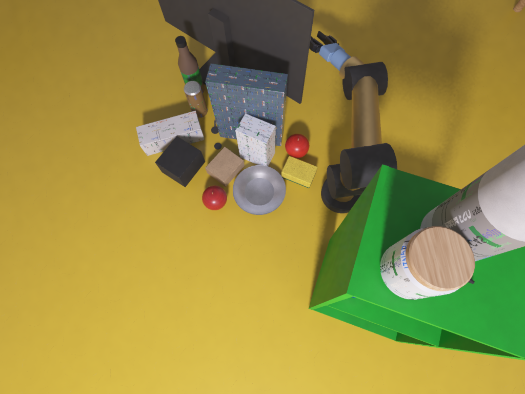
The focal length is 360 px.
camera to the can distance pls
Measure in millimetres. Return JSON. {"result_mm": 1103}
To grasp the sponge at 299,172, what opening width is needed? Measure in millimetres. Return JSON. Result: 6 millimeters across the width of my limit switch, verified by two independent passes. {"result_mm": 94}
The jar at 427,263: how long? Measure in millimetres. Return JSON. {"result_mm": 117}
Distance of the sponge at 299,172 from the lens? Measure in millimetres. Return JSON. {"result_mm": 1092}
